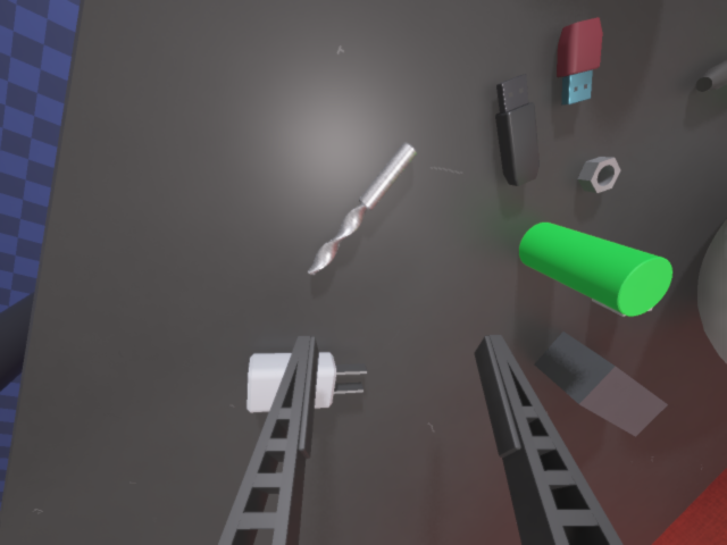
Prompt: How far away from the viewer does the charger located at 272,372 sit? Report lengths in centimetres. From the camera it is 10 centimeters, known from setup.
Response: 10 cm

